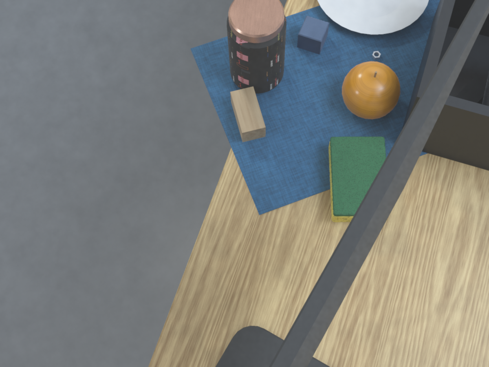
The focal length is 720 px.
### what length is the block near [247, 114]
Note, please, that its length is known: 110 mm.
110 mm

